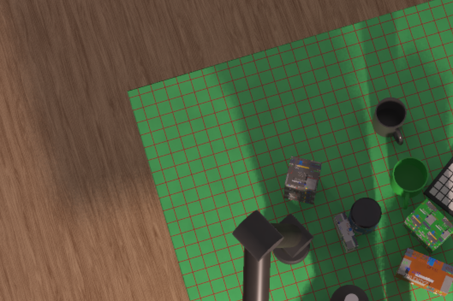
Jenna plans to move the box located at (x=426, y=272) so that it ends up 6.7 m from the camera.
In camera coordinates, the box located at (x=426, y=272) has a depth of 3.4 m.
